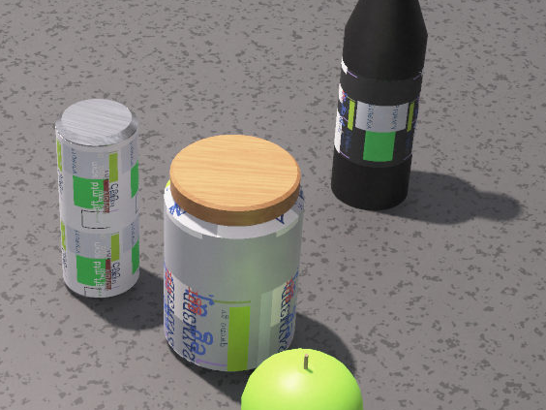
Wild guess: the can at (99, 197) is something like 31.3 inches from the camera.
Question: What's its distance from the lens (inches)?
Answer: 34.6 inches

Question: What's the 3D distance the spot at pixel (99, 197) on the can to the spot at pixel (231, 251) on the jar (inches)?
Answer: 4.4 inches

